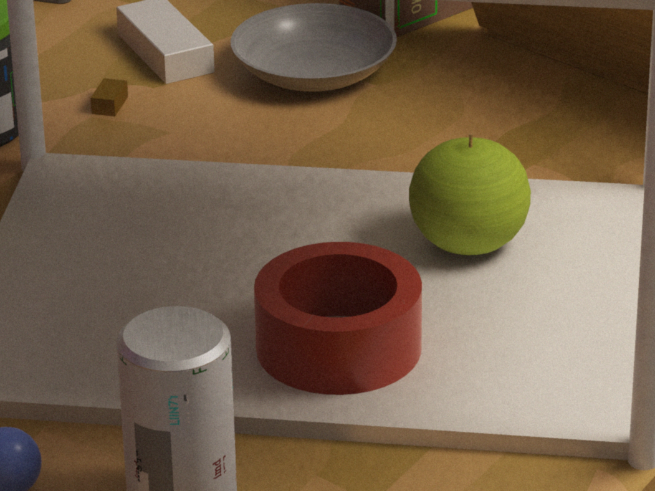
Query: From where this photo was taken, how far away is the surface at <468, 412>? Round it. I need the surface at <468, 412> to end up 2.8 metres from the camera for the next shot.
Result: 1.6 metres.
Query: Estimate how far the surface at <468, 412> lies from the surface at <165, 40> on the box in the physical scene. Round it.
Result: 0.5 metres.
